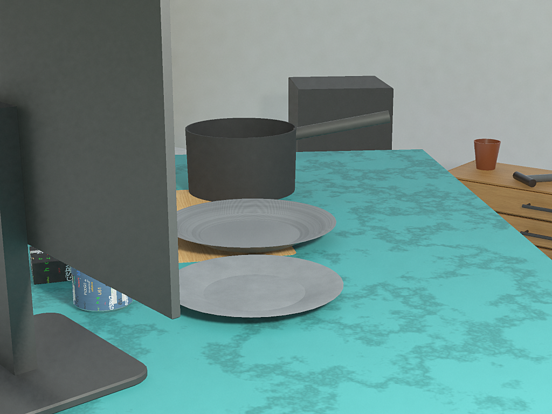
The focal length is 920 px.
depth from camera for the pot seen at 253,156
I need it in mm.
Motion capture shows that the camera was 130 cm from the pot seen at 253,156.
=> 1300 mm.
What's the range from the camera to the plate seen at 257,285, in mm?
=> 984 mm.
